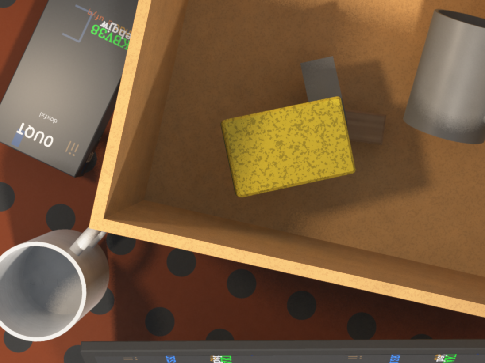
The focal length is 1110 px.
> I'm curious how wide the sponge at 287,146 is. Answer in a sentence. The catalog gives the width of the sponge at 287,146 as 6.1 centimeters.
The stated value is 6.1 centimeters.
